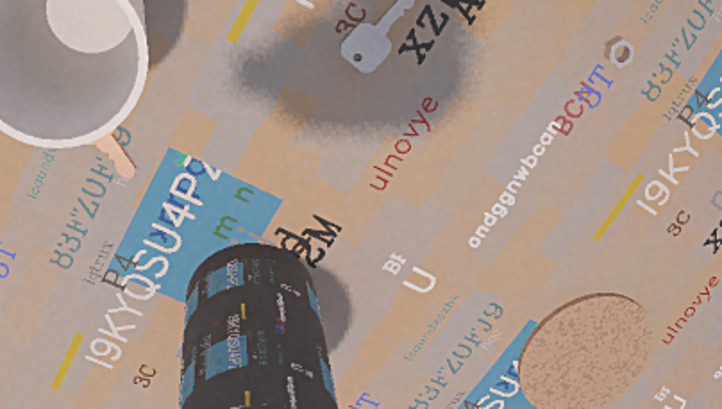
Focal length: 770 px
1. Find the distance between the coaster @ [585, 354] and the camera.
0.439 meters
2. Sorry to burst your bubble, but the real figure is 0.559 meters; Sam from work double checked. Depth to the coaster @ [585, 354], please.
0.559 meters
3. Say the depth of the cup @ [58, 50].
0.388 meters
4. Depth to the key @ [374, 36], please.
0.429 meters
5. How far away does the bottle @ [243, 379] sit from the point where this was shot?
0.358 meters
